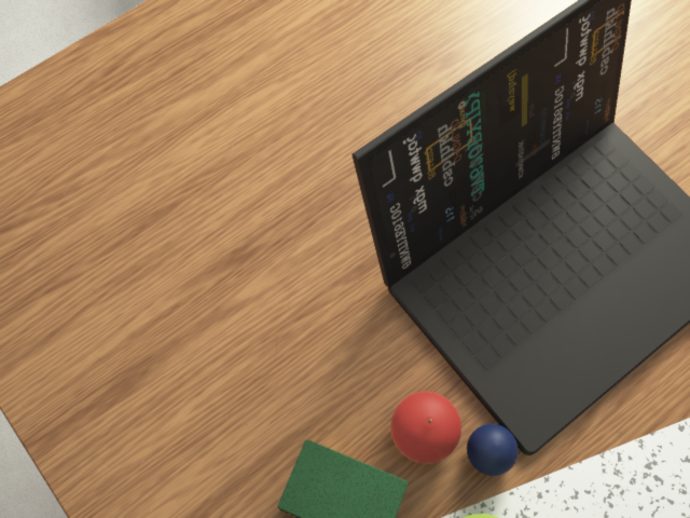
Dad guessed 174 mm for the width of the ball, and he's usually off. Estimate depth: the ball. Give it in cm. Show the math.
Real size ≈ 4.2 cm
Edges: (467, 450), (516, 450)
Size in the image = 516 − 467 = 49 px
Focal length ≈ 780 px
Depth = focal length × real size ÷ size in the image = 780 × 4.2 ÷ 49 = 66.9 cm
